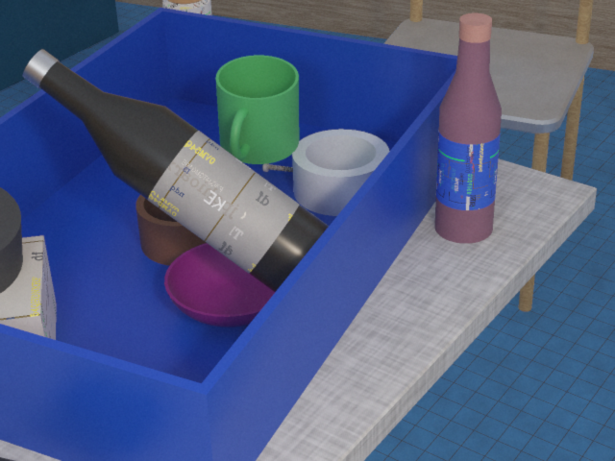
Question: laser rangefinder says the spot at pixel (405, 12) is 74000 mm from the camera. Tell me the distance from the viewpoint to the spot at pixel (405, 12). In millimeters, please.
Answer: Roughly 3582 mm. The 74000 mm figure must have the wrong number or unit.

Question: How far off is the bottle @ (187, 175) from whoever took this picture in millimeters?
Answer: 970 mm.

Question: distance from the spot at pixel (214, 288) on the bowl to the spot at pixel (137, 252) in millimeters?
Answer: 110 mm.

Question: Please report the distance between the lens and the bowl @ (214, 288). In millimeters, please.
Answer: 1095 mm.

